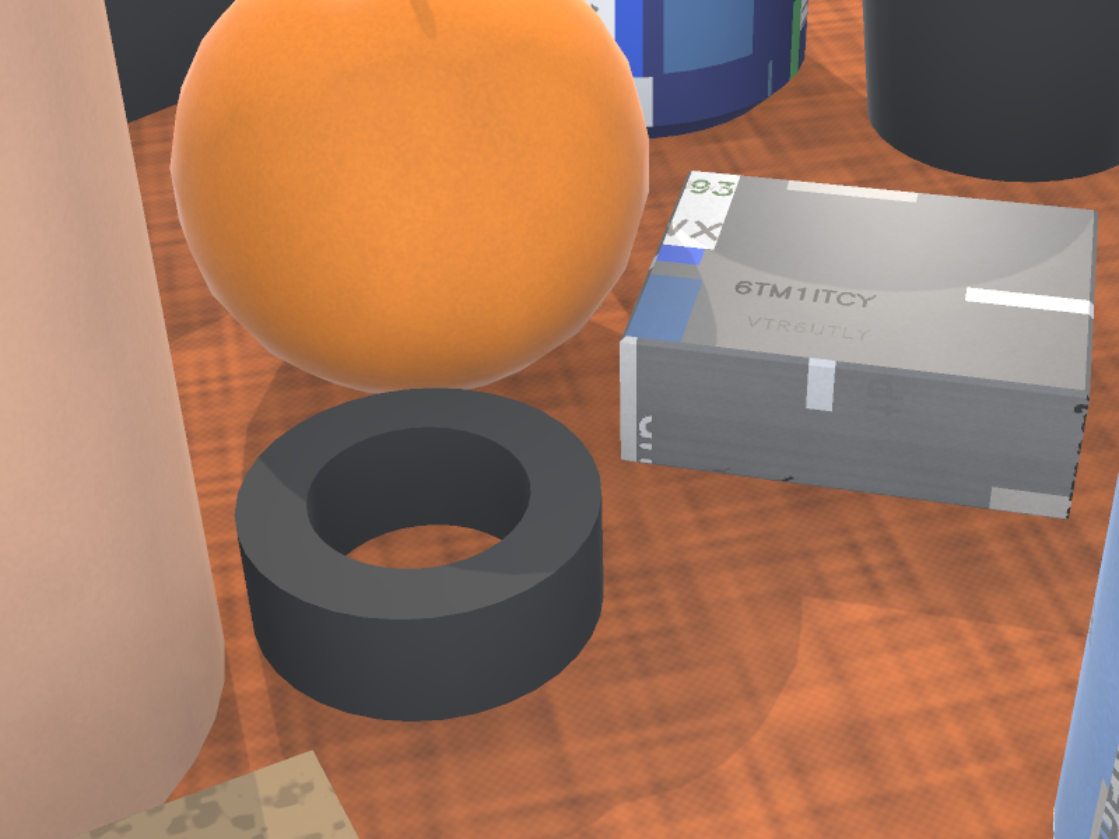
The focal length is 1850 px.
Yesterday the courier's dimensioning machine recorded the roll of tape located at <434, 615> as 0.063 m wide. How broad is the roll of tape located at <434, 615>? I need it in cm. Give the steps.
Real span = 6.3 cm, as given
Answer: 6.3 cm
